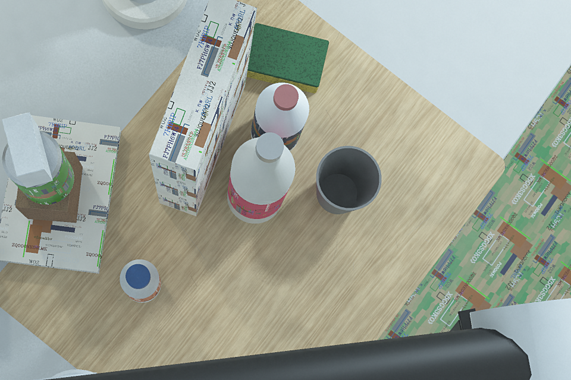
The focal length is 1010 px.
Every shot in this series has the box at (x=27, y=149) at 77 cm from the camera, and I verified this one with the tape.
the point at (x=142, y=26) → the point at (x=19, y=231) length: 24 cm
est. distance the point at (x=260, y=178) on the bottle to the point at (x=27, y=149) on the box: 19 cm
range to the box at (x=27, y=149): 77 cm
